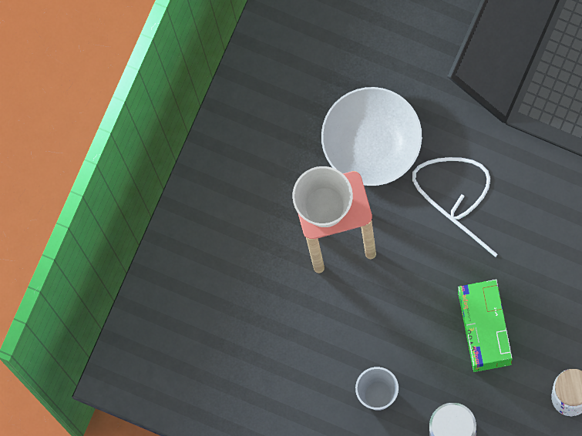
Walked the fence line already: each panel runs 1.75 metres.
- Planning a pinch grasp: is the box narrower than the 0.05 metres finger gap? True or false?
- false
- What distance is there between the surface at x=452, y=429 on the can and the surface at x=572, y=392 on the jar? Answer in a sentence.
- I'd say 0.2 metres.
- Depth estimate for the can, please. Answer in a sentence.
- That's 5.43 metres.
